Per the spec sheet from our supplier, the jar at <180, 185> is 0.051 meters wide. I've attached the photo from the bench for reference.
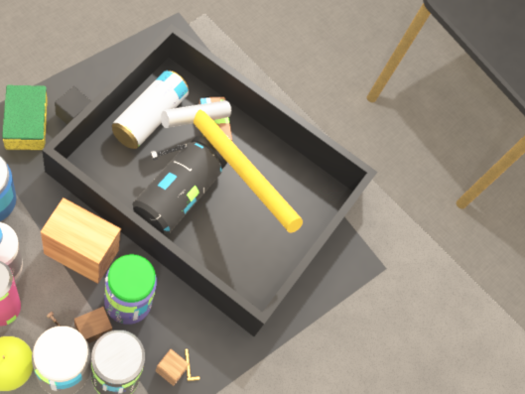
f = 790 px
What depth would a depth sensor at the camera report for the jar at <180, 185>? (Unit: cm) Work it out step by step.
Physical size = 5.1 cm (from the question)
Edges: (163, 169), (197, 199)
Size in pixels = √((197 - 163)² + (199 - 169)²) = 45 px
Distance from the camera = focal length · physical size / size in pixels = 790 · 5.1 / 45 = 89.5 cm
